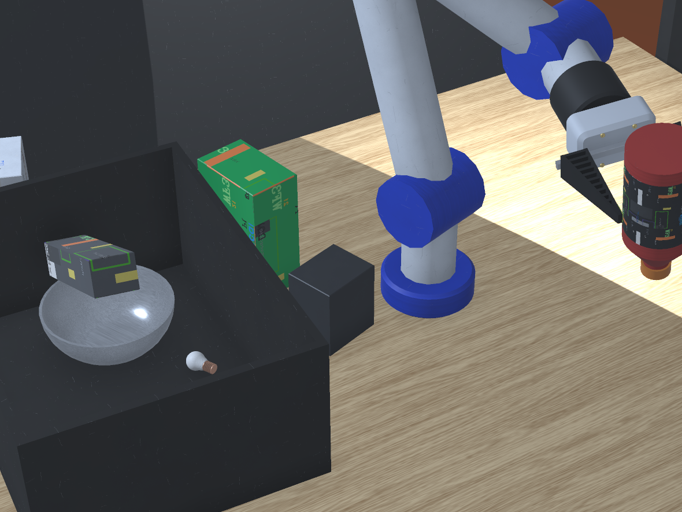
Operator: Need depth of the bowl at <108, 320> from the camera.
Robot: 1.59 metres
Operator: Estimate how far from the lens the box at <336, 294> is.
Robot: 1.51 metres
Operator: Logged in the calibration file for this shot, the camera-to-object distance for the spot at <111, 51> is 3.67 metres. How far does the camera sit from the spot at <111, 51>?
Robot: 3.67 metres
